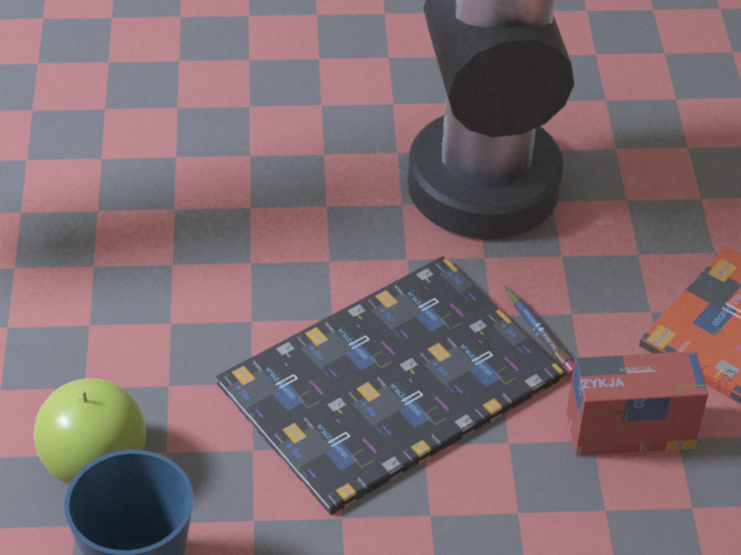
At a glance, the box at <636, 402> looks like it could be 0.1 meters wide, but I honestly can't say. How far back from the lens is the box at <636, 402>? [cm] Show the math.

Real span ≈ 9.7 cm
Opposite edges: (568, 407), (706, 399)
Span in the image = √((706 − 568)² + (407 − 399)²) = 138 px
Focal length ≈ 1790 px
Distance = focal length × real span / span in the image = 1790 × 9.7 / 138 = 125.8 cm
